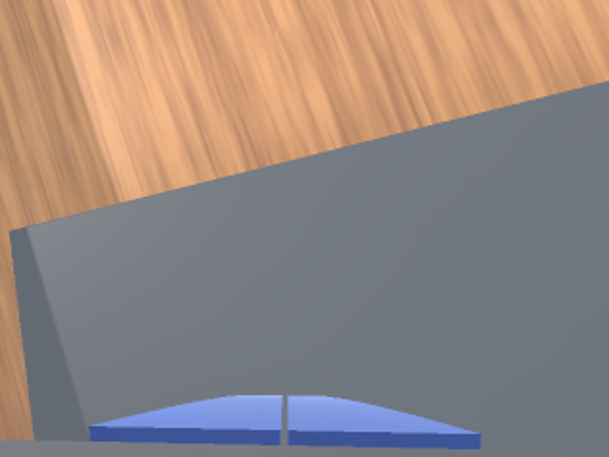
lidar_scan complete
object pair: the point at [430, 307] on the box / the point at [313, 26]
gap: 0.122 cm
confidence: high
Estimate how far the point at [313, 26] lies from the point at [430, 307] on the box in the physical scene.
It looks closer to 0.122 metres, so I'd double-check that 0.122 cm.
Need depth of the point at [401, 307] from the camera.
0.279 metres.
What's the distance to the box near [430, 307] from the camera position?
0.277 metres.
